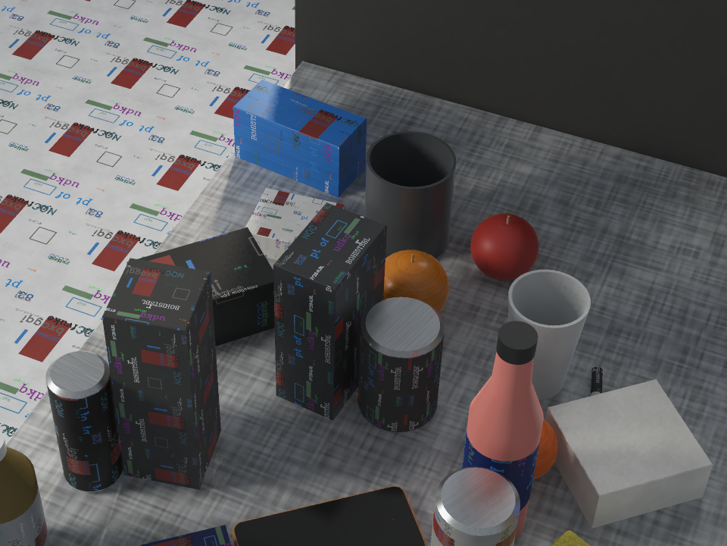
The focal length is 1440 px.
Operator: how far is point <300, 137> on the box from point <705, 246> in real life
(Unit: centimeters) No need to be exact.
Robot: 44 centimetres
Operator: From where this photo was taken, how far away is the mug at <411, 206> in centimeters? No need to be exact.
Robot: 142 centimetres
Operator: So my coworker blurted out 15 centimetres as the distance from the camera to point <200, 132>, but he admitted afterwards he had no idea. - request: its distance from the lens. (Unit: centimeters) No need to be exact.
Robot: 303 centimetres
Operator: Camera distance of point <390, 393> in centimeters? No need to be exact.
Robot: 128 centimetres
